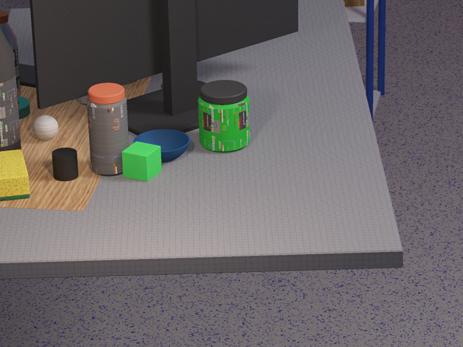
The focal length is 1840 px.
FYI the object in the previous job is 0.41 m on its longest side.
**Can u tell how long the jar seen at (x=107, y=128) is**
0.15 m

